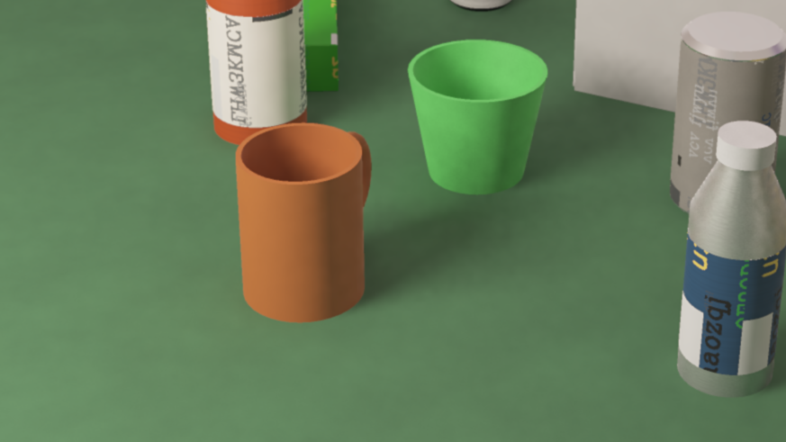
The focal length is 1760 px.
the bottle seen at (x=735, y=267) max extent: 6 inches
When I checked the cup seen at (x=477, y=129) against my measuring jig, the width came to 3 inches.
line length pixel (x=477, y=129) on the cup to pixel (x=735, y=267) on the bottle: 10 inches
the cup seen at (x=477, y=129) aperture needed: 3 inches
